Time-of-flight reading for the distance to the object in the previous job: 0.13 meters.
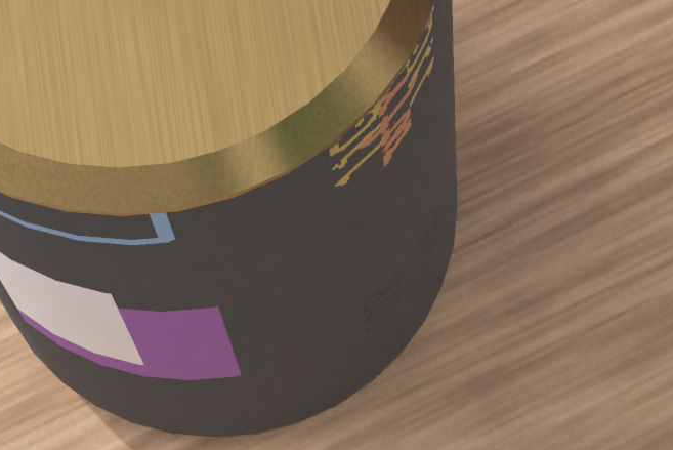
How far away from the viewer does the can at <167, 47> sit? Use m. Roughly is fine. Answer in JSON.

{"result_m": 0.27}

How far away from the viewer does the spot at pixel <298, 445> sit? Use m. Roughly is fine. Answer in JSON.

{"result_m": 0.37}

